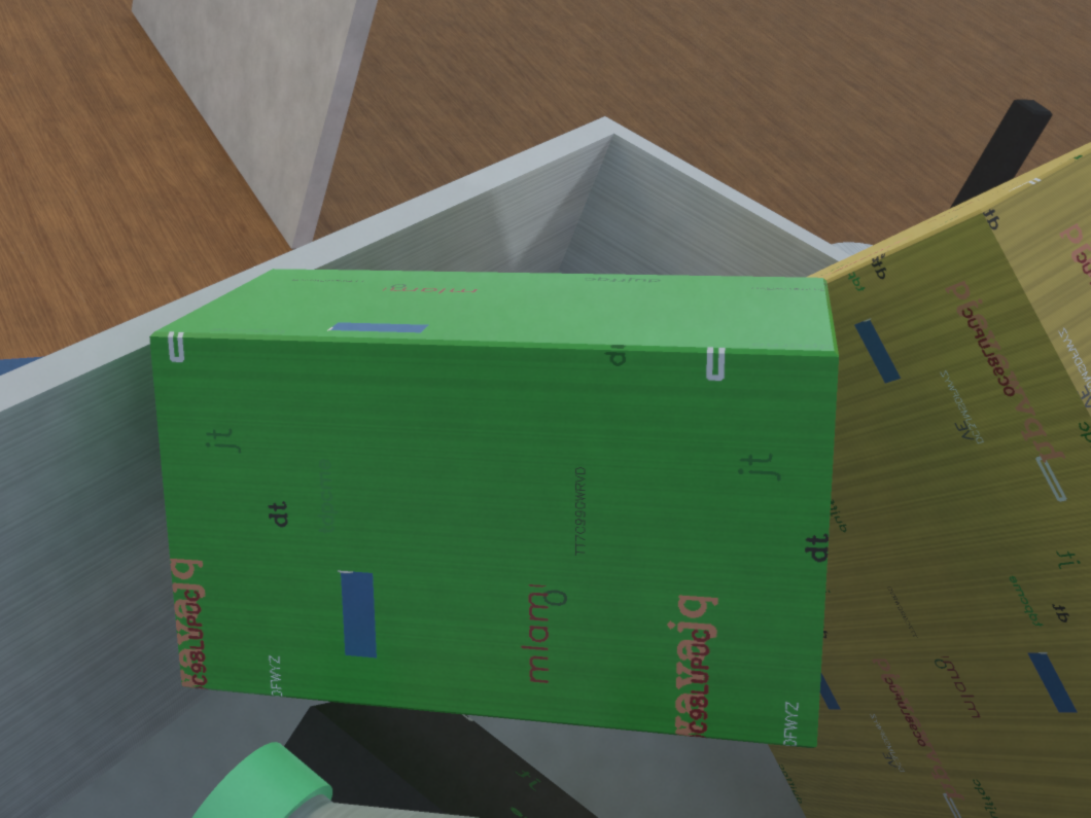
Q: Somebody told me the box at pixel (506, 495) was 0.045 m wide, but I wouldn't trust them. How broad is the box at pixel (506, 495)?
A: 0.127 m
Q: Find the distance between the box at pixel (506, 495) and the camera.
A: 0.249 m
